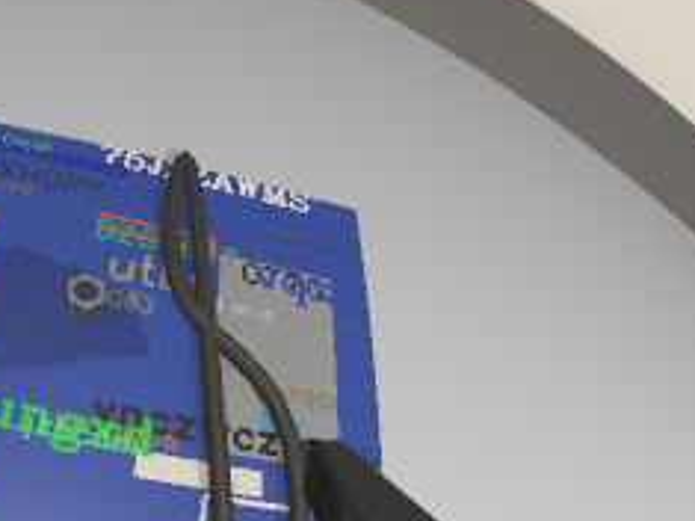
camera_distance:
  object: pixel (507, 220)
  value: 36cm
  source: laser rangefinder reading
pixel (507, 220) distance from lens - 36cm
